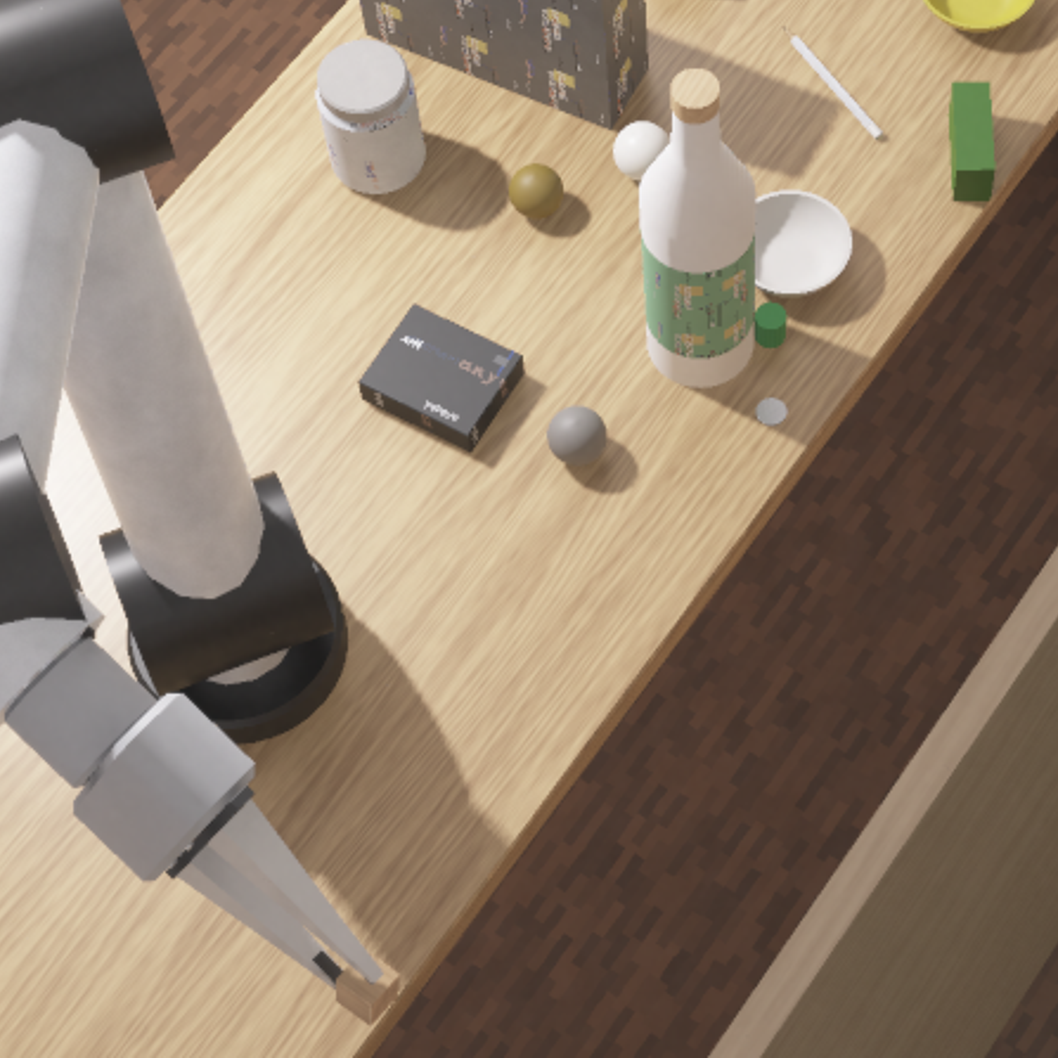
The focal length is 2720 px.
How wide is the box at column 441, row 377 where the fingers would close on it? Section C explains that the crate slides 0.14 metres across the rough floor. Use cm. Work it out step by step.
Depth ~ 189.3 cm
Endpoints: (383, 348), (500, 406)
Size in the image = sqrt((500 - 383)**2 + (406 - 348)**2) = 131 px
Actual size = depth * size in the image / focal length = 189.3 * 131 / 2720 = 9.1 cm
